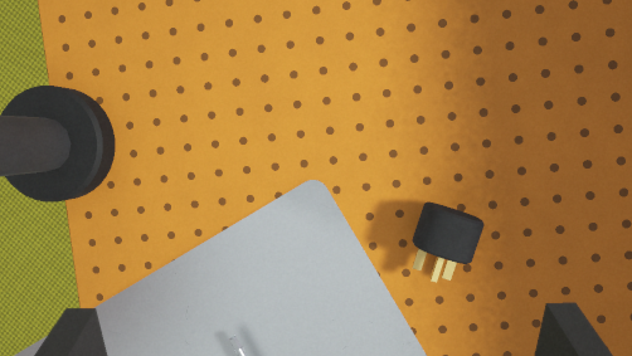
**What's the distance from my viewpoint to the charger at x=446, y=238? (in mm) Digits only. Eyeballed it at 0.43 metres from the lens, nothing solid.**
336

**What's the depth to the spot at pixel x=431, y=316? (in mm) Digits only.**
382

